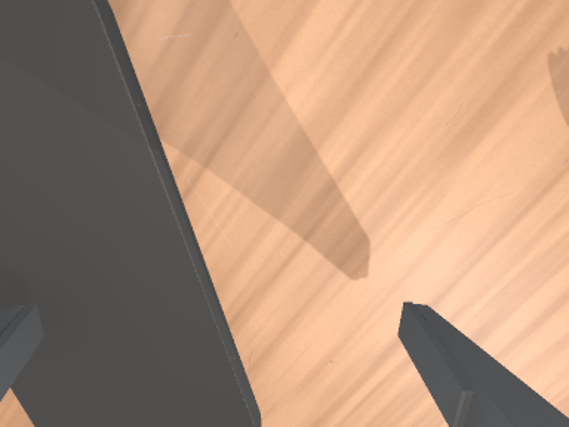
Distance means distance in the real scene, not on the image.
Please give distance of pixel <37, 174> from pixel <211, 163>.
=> Roughly 0.045 m
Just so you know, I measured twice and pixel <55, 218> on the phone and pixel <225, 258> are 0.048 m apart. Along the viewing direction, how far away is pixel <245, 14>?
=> Roughly 0.097 m
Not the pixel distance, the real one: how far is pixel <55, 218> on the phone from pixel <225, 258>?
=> 0.048 m
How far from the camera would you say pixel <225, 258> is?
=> Roughly 0.119 m
